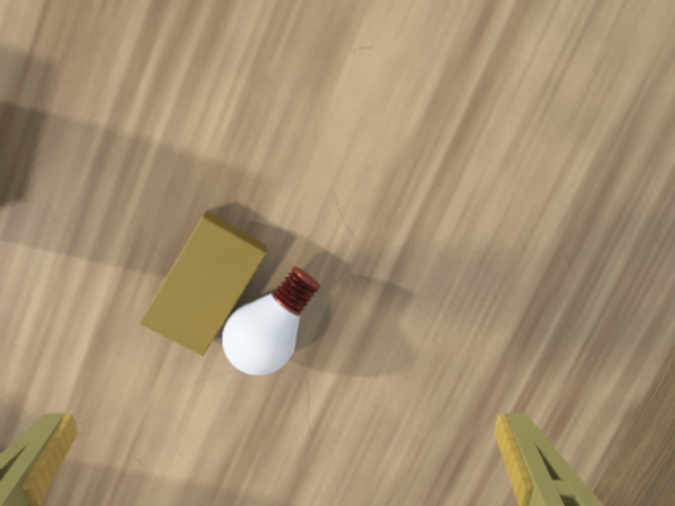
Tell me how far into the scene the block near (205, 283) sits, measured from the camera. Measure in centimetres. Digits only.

17.4

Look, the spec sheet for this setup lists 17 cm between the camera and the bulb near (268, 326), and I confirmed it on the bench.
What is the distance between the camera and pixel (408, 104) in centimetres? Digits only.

18.2

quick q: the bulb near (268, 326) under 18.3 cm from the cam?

yes

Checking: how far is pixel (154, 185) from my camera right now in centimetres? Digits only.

17.6

